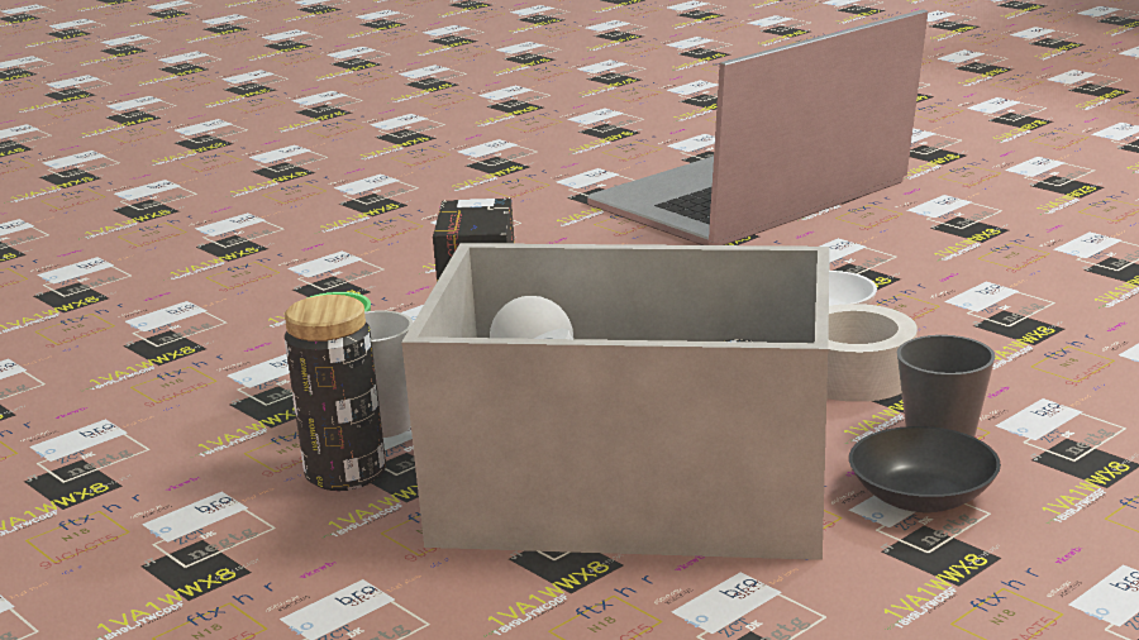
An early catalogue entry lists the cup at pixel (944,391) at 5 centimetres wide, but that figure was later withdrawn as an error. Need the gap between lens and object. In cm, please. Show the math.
True size: about 7.0 cm
Edge pixels: (900, 375), (986, 389)
Apparent size = sqrt((986 - 900)^2 + (389 - 375)^2) = 87 px
Focal length: about 1600 px
Depth = focal length * true size / apparent size = 1600 * 7.0 / 87 = 128.7 cm
